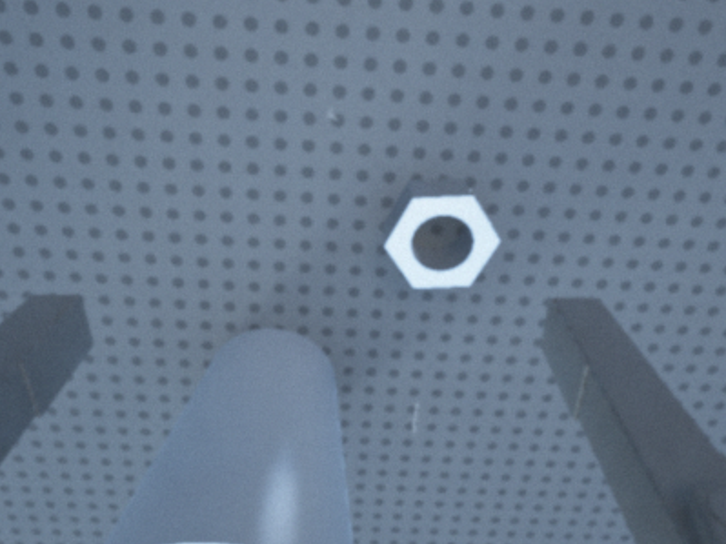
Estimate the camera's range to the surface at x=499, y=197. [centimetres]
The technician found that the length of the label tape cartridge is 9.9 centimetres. 21.7 centimetres
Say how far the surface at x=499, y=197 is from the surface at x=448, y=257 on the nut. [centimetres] 3.3 centimetres
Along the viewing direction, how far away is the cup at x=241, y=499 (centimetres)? 16.1 centimetres
